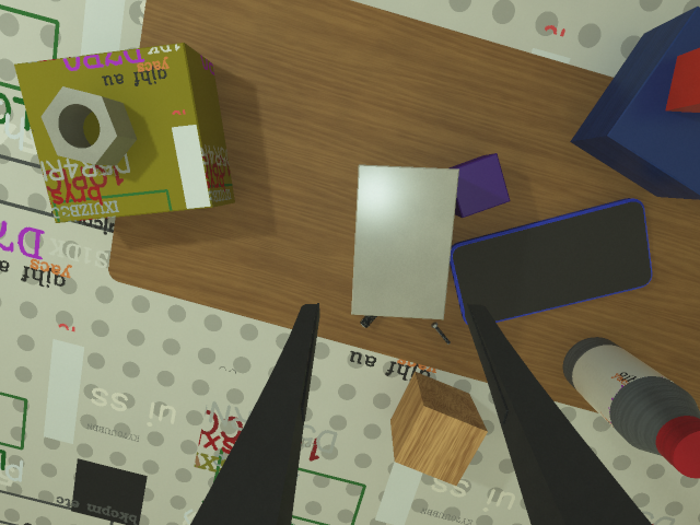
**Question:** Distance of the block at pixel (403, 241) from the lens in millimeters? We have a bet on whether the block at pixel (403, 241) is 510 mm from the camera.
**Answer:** 226 mm

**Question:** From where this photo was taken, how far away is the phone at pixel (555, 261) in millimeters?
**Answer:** 288 mm

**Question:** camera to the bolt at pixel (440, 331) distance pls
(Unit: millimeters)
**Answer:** 308 mm

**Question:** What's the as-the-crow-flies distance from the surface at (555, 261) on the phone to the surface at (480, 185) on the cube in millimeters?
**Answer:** 89 mm

